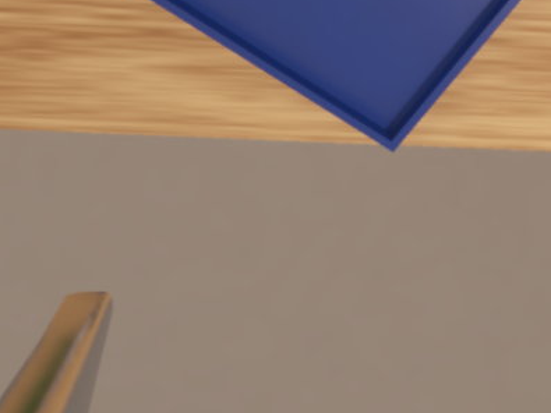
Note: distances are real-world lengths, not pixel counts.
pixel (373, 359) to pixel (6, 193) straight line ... 25 inches
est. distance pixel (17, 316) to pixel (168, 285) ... 10 inches
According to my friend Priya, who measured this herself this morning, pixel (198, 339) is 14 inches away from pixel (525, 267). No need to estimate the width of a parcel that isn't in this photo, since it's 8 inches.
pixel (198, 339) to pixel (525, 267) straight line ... 14 inches
